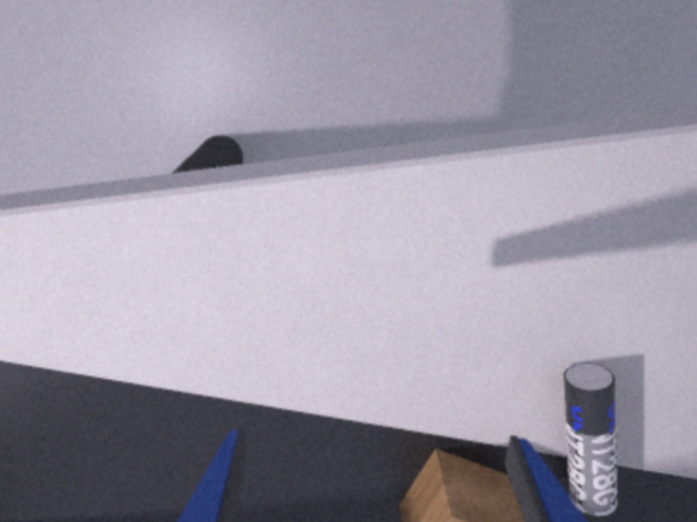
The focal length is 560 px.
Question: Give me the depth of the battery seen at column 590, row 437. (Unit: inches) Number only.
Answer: 8.9

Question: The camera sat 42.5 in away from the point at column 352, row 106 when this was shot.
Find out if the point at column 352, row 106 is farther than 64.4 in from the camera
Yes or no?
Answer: No.

